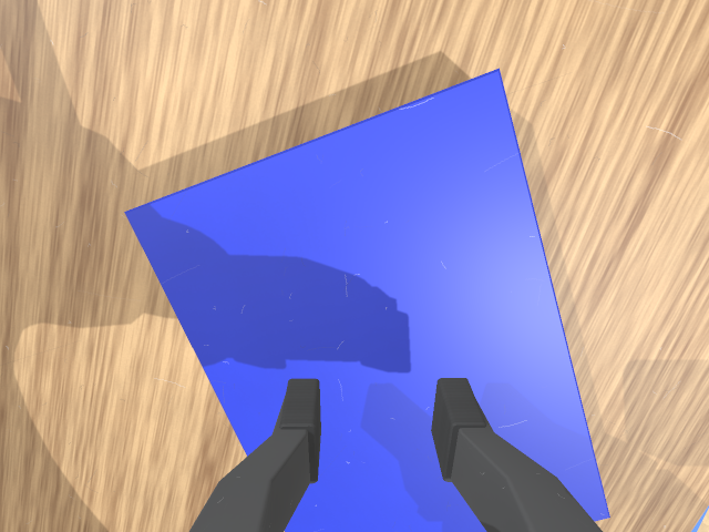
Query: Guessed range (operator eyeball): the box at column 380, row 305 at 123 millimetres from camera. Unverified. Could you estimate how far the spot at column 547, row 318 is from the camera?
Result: 145 millimetres
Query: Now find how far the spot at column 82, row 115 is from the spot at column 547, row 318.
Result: 193 millimetres
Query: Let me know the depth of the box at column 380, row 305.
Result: 145 millimetres
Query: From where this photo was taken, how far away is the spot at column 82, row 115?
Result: 157 millimetres
